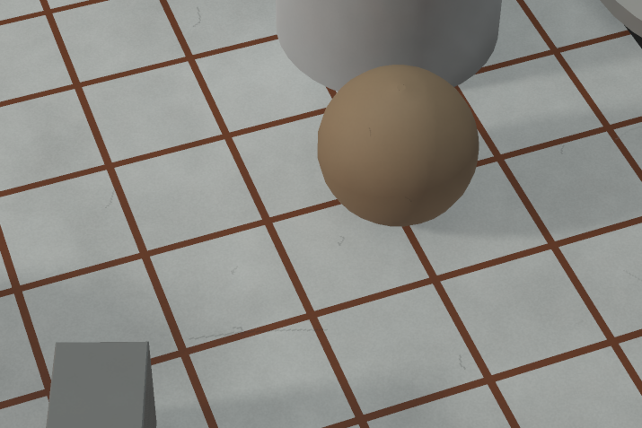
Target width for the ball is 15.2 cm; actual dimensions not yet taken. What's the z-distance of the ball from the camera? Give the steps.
True size: about 5.5 cm
Edges: (318, 145), (479, 145)
Size in the image = 479 - 318 = 161 px
Focal length: about 1740 px
Depth = focal length * true size / size in the image = 1740 * 5.5 / 161 = 59.4 cm
